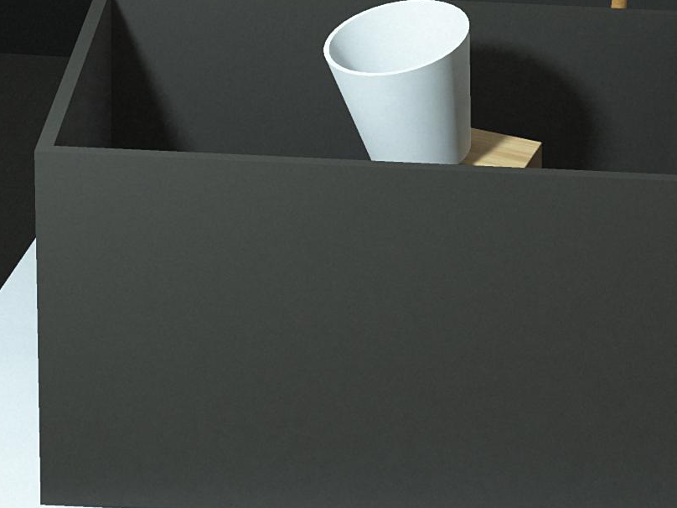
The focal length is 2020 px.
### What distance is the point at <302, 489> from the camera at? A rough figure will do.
1.16 meters

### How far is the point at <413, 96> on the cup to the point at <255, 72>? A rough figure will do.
0.2 meters

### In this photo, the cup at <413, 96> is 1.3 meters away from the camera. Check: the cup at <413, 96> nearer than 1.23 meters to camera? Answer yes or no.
No

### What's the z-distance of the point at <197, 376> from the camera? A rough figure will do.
1.23 meters

